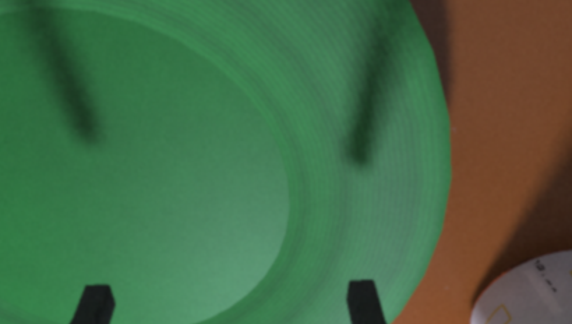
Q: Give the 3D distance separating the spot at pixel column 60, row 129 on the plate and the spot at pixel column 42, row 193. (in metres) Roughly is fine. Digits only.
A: 0.03
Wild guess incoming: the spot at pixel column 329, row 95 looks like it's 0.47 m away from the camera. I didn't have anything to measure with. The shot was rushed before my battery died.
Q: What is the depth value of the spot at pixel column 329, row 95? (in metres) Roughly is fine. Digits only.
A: 0.14
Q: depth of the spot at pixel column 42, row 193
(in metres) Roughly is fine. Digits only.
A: 0.16
